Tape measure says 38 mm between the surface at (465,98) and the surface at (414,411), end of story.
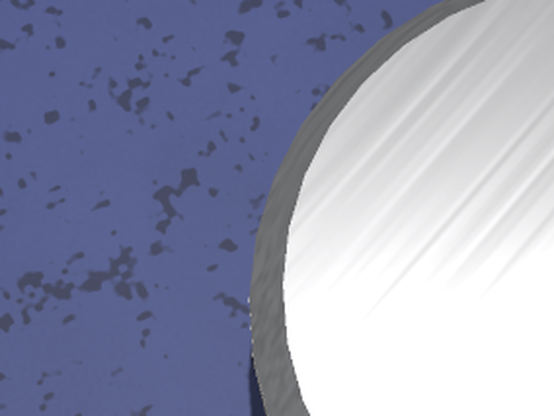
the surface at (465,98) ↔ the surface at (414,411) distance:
38 mm
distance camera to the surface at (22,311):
239 mm
